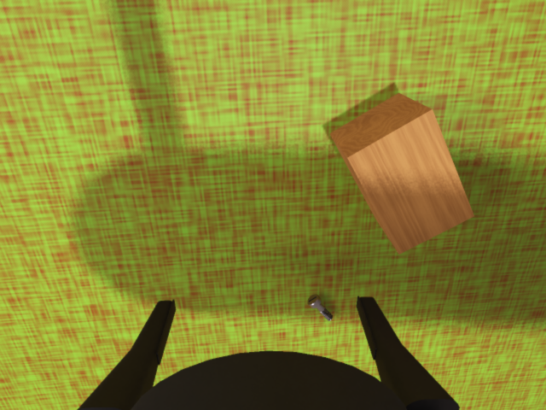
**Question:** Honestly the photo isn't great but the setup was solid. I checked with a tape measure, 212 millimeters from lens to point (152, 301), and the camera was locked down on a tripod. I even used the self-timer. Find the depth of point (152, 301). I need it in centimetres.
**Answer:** 21.2cm.

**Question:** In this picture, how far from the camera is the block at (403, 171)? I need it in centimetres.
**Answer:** 15.1cm.

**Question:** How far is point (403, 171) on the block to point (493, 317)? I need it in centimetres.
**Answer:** 14.6cm.

